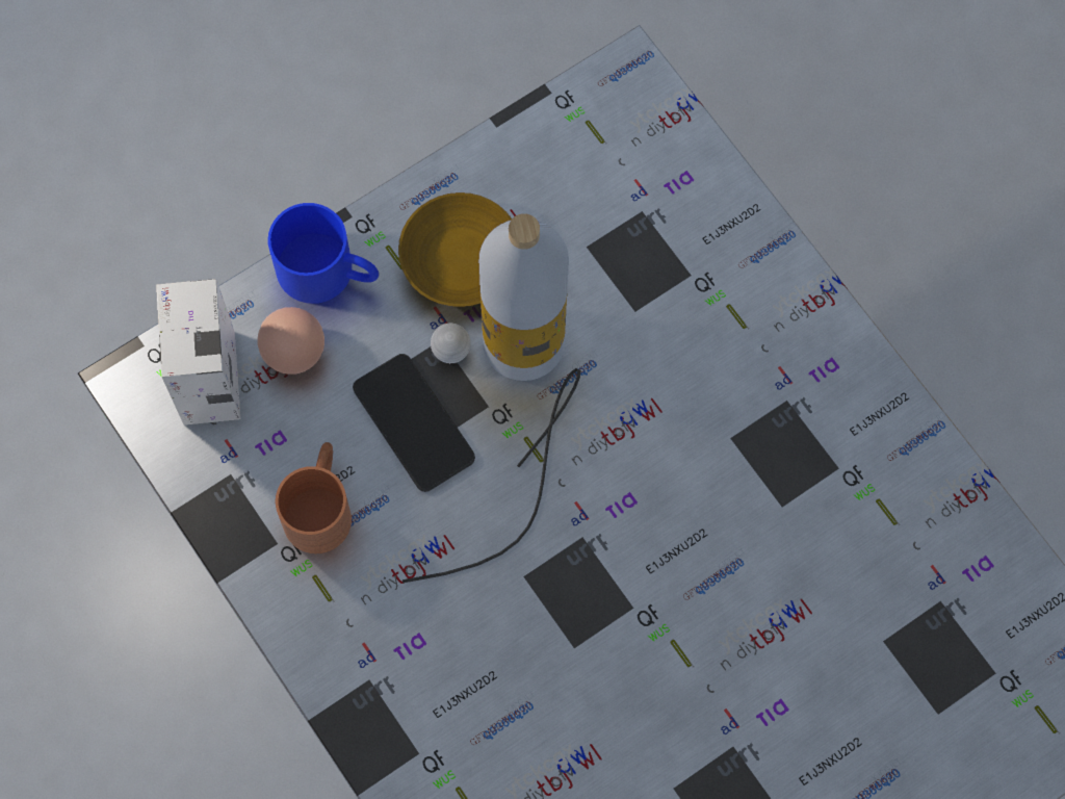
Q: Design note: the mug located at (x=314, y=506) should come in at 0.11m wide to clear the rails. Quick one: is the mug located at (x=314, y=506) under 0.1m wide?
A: Yes
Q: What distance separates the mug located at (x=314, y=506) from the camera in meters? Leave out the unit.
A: 2.34
